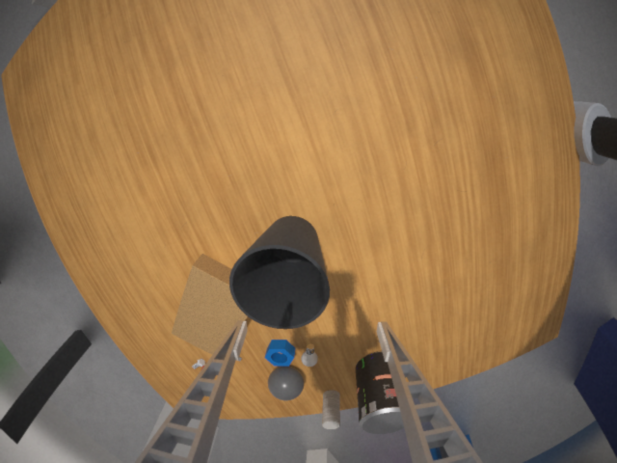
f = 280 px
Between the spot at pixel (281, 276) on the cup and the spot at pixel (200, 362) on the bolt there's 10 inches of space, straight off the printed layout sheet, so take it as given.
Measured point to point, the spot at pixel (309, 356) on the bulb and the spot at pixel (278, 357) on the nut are 2.1 inches apart.
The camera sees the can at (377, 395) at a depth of 12.4 inches.
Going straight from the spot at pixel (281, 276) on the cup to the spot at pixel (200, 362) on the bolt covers 10 inches.
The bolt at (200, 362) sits 16.4 inches from the camera.
